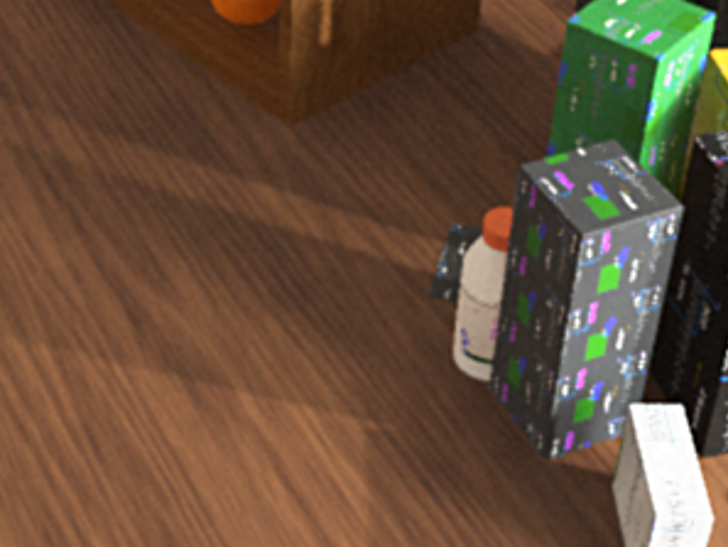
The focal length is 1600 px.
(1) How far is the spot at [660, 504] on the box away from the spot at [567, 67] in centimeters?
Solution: ~31 cm
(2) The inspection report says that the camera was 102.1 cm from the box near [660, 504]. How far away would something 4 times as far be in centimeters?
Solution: That would be 408.4 cm.
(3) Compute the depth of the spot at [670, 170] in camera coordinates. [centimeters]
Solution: The camera is 125.3 cm from the spot at [670, 170].
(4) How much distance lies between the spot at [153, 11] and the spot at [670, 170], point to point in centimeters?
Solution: I get 55.2 cm.
